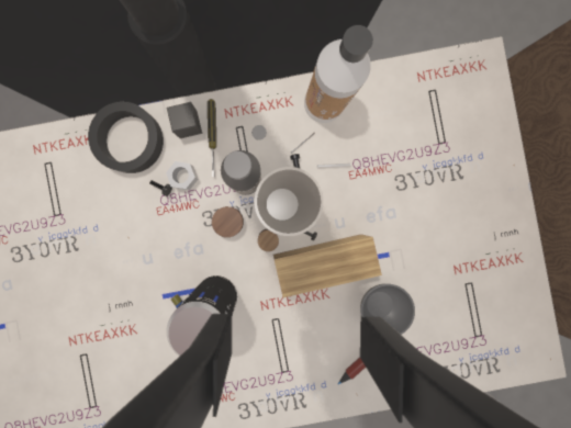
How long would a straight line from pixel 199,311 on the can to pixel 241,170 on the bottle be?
16 cm.
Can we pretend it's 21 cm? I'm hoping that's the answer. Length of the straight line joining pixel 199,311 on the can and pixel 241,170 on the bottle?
16 cm.
